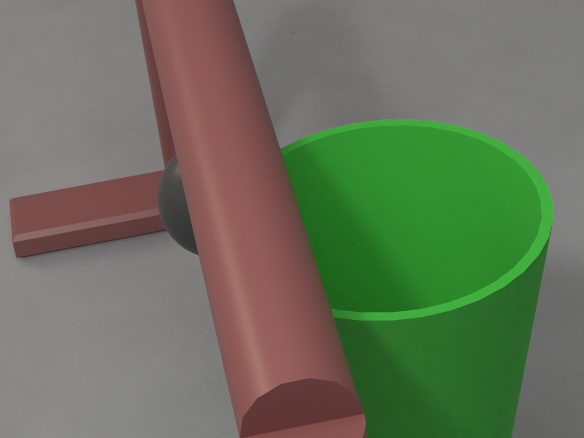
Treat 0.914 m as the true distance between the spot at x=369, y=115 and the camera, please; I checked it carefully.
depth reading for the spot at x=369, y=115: 0.914 m.
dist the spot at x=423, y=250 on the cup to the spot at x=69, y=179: 0.335 m.
